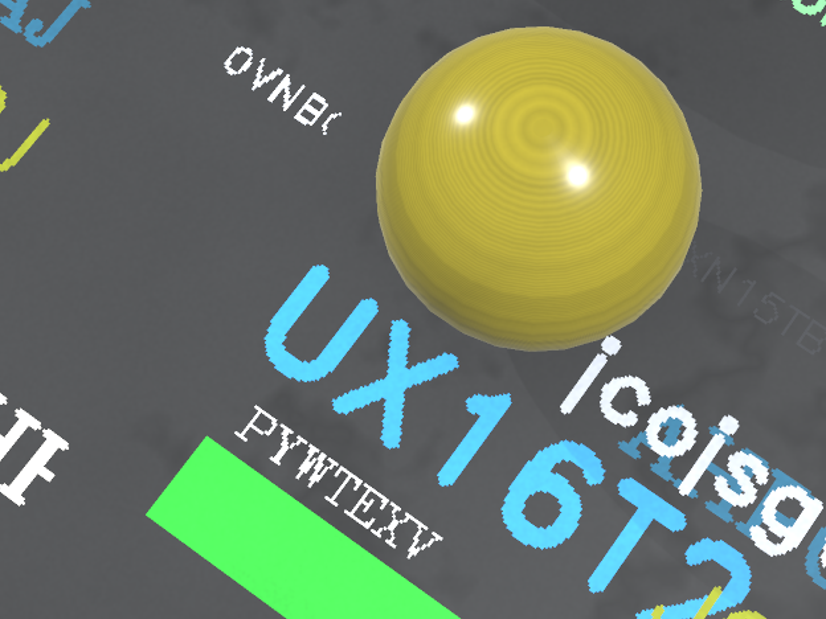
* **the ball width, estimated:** 38 mm
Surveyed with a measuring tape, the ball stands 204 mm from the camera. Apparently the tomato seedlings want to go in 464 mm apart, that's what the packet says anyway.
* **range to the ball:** 204 mm
